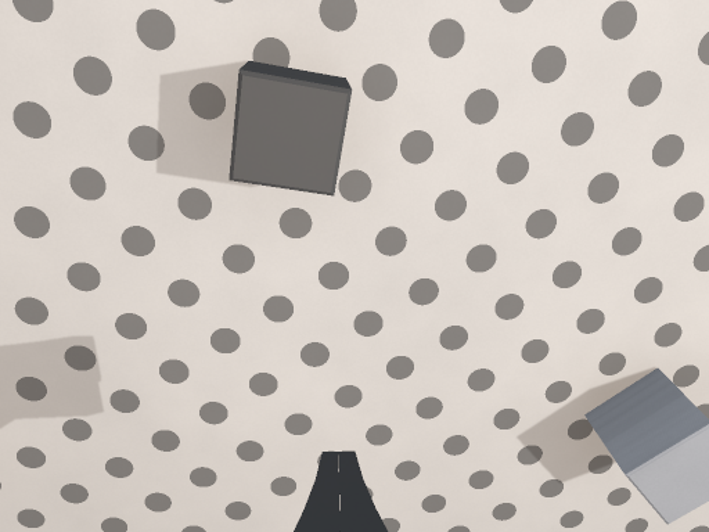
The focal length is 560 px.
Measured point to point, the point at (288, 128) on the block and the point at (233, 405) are 11.6 cm apart.
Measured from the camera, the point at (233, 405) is 21.4 cm away.
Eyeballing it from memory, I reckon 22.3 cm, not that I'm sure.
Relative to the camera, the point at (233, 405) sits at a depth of 21.4 cm.
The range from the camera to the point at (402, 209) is 18.6 cm.
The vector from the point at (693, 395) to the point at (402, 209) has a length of 14.7 cm.
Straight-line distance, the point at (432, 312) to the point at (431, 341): 1.2 cm.
